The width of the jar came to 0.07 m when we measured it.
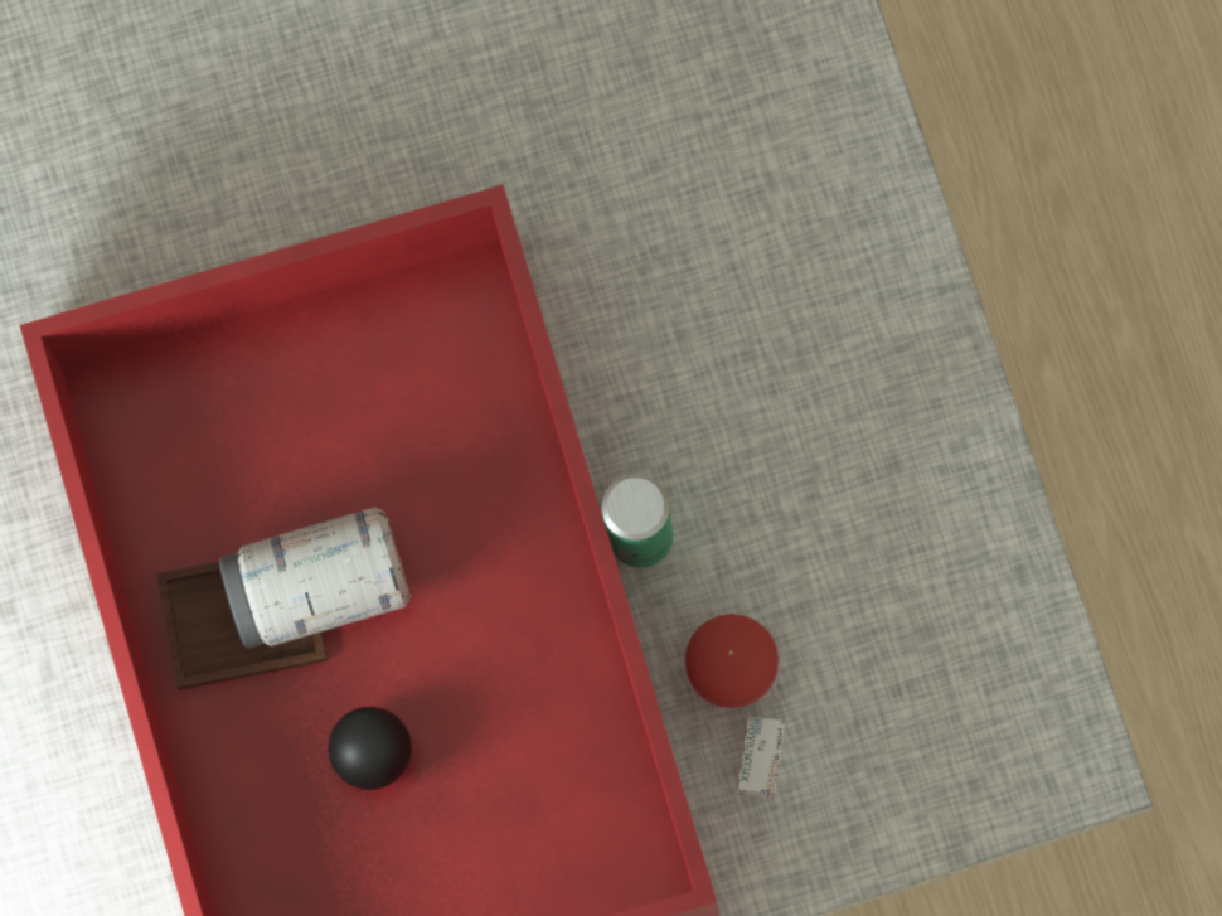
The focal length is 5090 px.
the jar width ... 0.07 m
